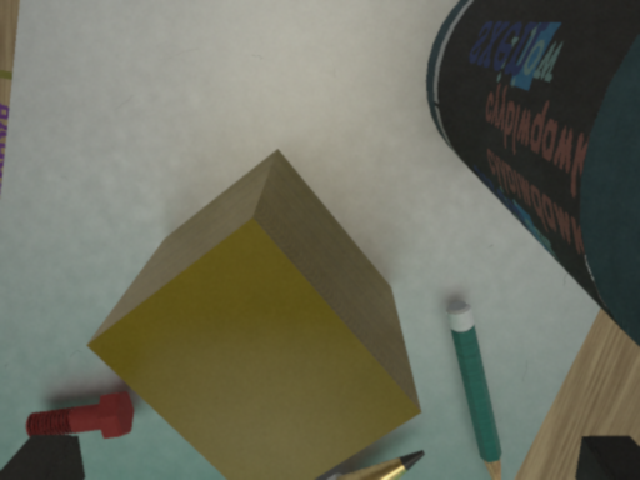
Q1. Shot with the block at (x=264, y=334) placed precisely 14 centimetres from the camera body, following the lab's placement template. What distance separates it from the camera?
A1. 14 centimetres.

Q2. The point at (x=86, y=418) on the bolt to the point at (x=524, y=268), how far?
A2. 17.1 centimetres.

